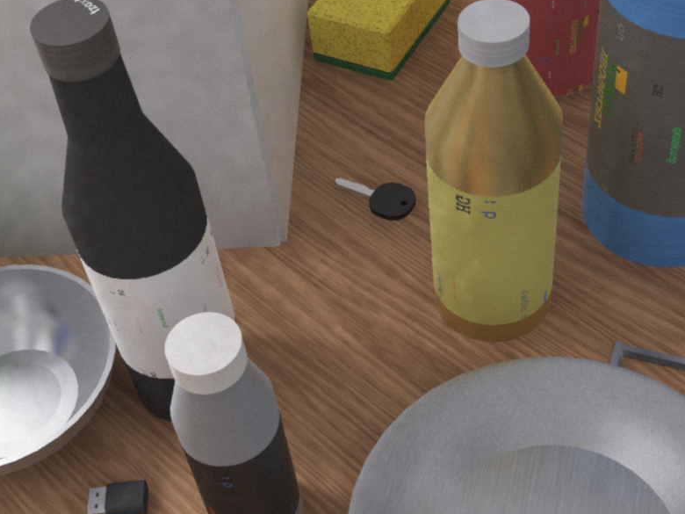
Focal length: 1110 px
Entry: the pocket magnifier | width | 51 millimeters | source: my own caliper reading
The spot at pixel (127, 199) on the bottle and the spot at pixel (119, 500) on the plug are 161 millimeters apart.
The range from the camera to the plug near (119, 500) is 532 millimeters.
